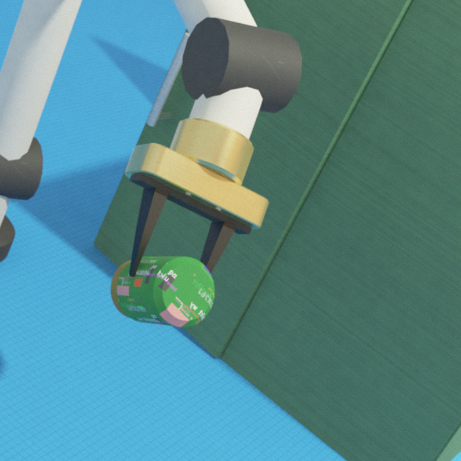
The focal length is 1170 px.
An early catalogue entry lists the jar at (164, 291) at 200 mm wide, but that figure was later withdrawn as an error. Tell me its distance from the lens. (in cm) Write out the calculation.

Actual span ≈ 6.0 cm
Edges: (161, 324), (163, 256)
Span in pixels = √((163 - 161)² + (324 - 256)²) = 68 px
Distance from the camera = focal length × actual span / span in pixels = 1170 × 6.0 / 68 = 103.2 cm
